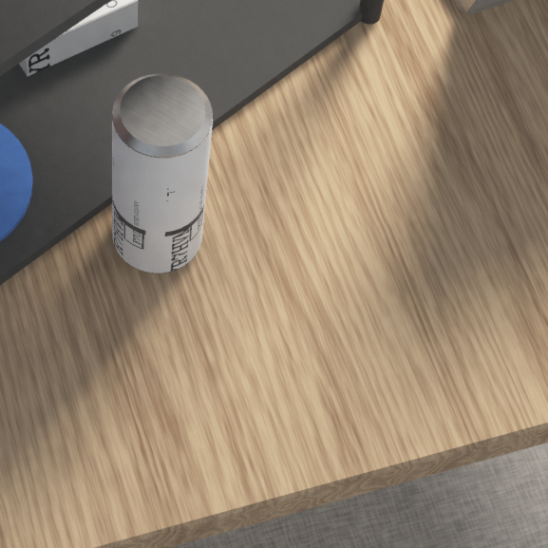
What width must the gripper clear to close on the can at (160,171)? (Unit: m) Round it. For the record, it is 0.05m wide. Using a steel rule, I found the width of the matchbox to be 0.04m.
0.05

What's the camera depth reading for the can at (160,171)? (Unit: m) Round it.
0.89

